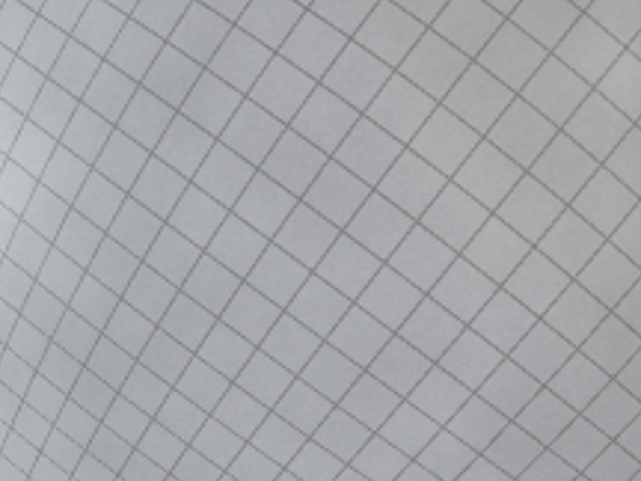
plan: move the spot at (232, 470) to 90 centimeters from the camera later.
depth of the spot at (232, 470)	12.5 centimeters
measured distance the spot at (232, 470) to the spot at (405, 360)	4.2 centimeters
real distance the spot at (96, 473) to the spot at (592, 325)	10.4 centimeters
